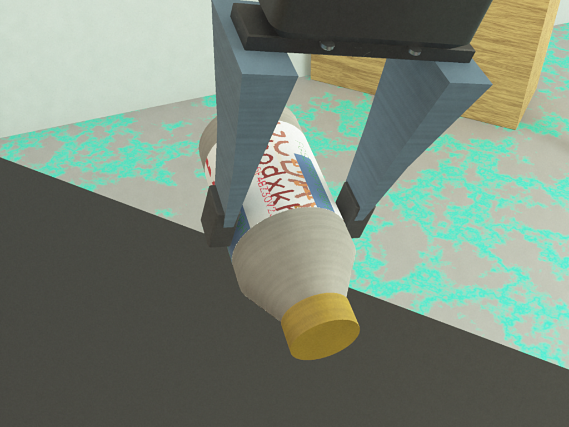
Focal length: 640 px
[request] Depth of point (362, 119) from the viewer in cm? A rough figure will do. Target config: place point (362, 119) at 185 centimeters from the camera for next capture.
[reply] About 205 centimeters.
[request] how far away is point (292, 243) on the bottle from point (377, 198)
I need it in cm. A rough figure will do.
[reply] Just about 5 centimeters.
